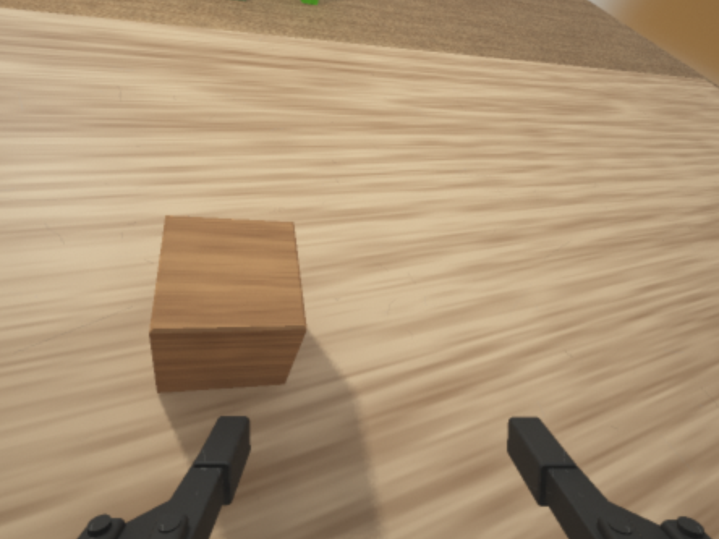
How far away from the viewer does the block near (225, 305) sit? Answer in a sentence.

Seen from the camera, the block near (225, 305) lies at a depth of 5.7 in.

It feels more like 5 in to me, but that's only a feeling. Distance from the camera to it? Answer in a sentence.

Relative to the camera, the block near (225, 305) sits at a depth of 5.7 in.

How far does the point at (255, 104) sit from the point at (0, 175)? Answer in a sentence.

Between the point at (0, 175) and the point at (255, 104), the distance is 6.3 in.

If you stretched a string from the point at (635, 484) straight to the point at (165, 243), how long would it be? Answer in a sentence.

From the point at (635, 484) to the point at (165, 243) it is 9.1 in.

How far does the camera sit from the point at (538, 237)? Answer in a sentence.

Relative to the camera, the point at (538, 237) sits at a depth of 11.9 in.

